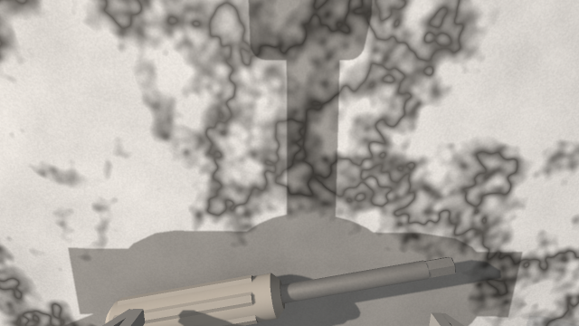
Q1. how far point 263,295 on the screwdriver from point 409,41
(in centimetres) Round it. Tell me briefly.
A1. The Euclidean distance from point 263,295 on the screwdriver to point 409,41 measures 10 cm.

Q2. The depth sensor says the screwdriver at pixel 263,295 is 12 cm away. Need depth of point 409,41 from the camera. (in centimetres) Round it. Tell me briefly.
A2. Point 409,41 has a depth from the camera of 11 cm.

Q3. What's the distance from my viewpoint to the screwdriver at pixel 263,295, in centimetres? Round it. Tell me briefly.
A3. The screwdriver at pixel 263,295 sits 12 cm from the camera.

